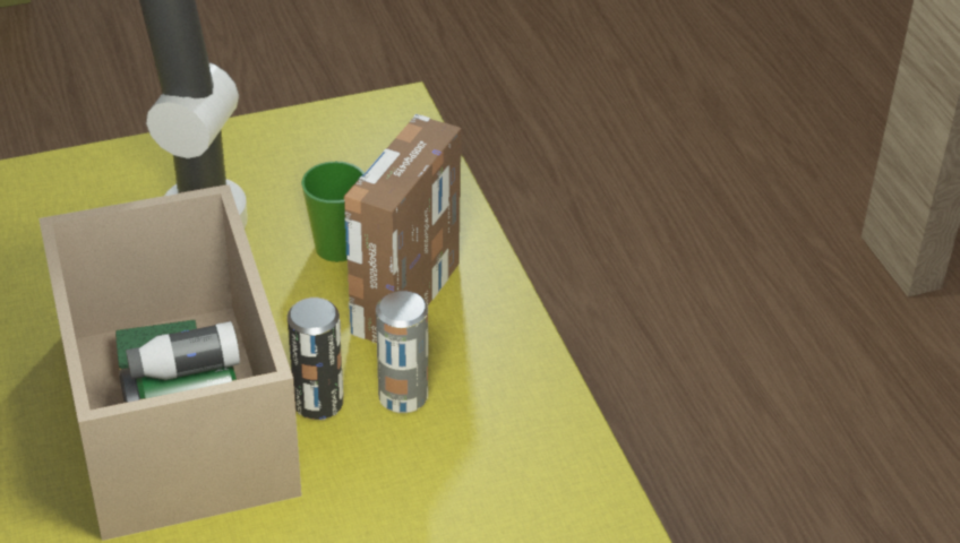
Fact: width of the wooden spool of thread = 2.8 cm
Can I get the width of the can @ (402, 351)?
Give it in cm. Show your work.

Depth ~ 177.1 cm
Edge pixels: (377, 351), (427, 351)
Span in the image = 427 - 377 = 50 px
Focal length ~ 1720 px
Physical span = depth * span in the image / focal length = 177.1 * 50 / 1720 = 5.1 cm
